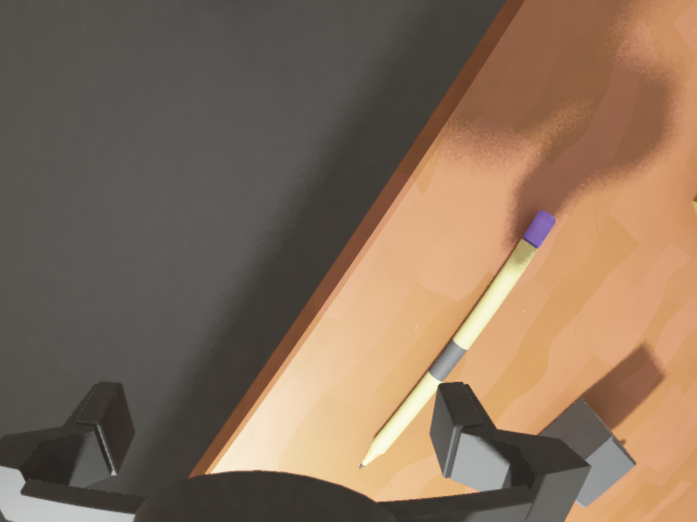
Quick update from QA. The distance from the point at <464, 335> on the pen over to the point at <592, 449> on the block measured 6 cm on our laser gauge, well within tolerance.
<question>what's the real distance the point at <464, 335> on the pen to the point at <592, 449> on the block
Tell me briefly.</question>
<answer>Straight line: 6 cm.</answer>
